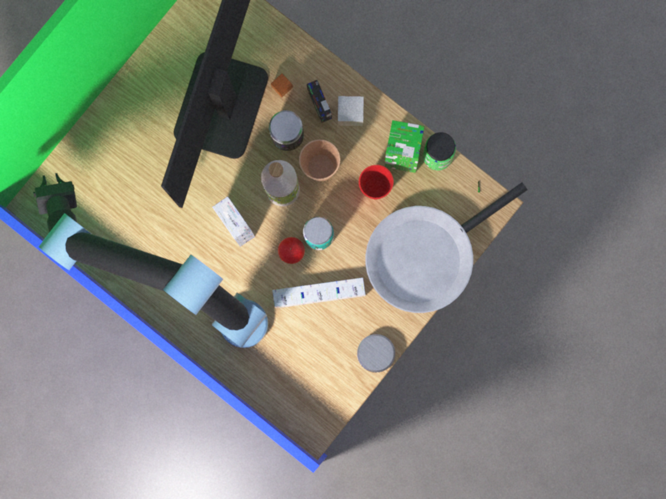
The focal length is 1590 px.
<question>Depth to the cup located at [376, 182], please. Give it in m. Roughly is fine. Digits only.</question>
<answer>3.6</answer>
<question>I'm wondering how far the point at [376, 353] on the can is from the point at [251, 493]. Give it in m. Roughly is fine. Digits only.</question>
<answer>0.9</answer>
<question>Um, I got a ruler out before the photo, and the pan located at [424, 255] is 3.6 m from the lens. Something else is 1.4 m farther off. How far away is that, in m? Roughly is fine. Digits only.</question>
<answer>5</answer>
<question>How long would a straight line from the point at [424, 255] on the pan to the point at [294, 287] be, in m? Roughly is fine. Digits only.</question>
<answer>0.3</answer>
